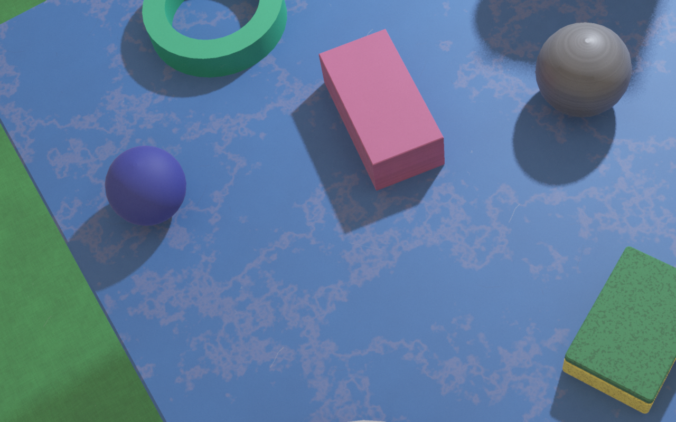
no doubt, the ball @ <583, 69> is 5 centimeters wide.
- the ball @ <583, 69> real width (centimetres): 5
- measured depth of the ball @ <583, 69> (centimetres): 56
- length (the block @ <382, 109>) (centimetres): 9
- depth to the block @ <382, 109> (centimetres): 58
